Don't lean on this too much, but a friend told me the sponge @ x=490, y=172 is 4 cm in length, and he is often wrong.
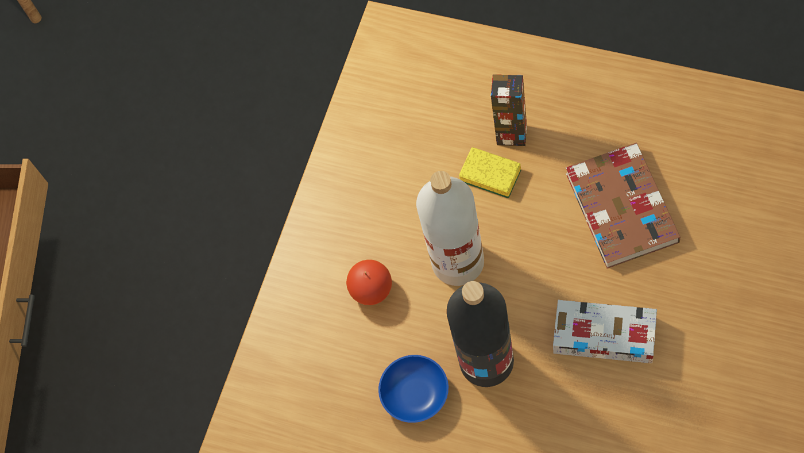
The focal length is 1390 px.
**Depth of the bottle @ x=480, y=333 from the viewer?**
201 cm

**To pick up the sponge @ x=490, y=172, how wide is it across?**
6 cm

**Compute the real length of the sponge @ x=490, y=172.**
9 cm

